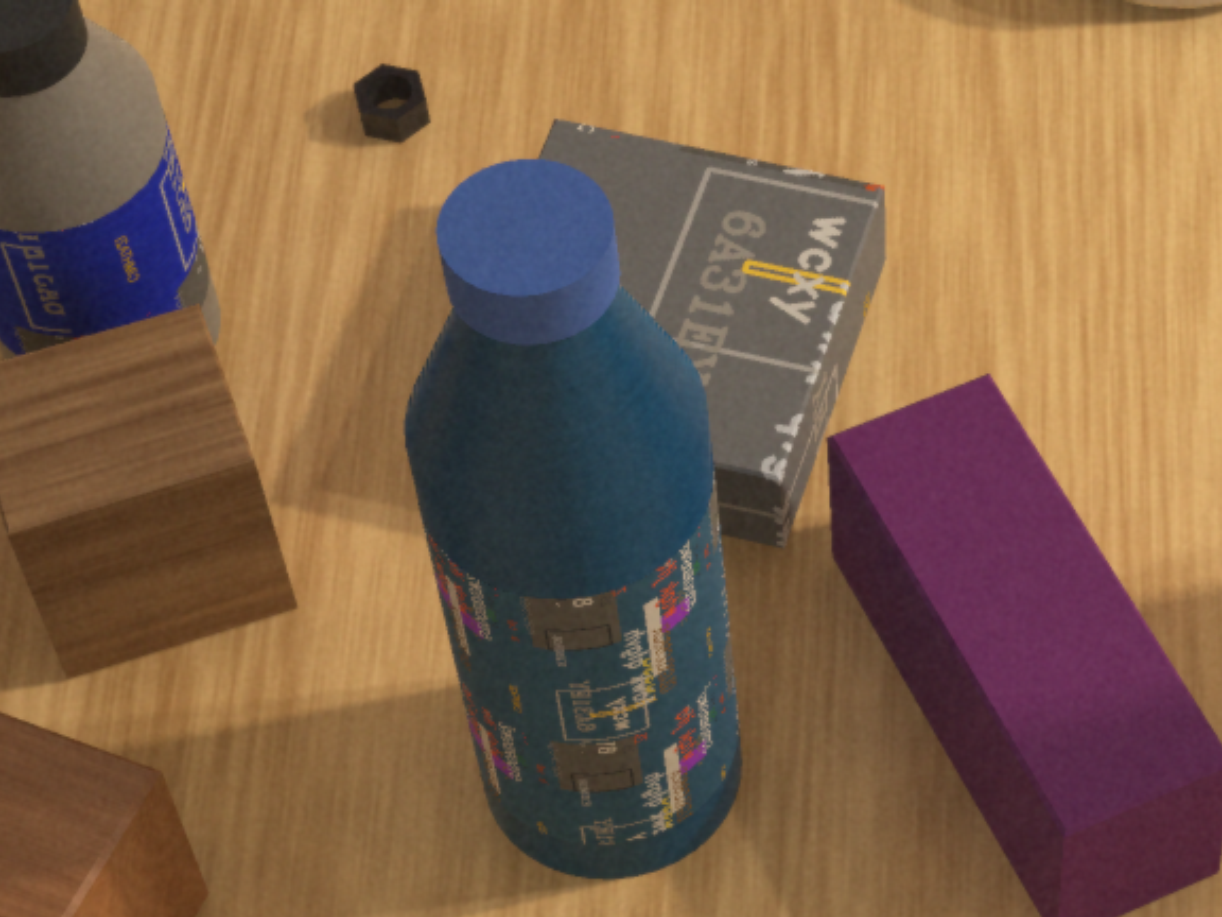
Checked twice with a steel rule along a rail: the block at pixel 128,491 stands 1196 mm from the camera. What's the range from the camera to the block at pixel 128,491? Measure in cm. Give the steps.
Distance from the camera ≈ 119.6 cm (as stated)
Answer: 119.6 cm
